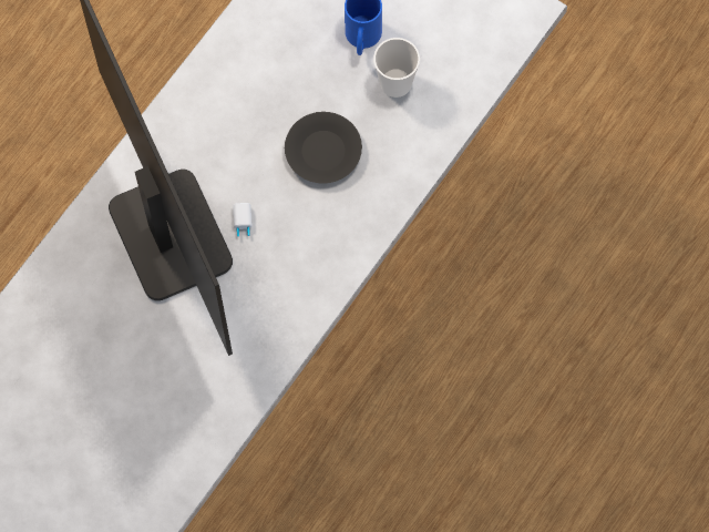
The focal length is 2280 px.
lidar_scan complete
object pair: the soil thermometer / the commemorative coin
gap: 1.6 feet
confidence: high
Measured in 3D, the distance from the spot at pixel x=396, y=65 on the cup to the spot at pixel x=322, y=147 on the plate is 0.7 feet.
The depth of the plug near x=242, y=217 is 13.6 feet.
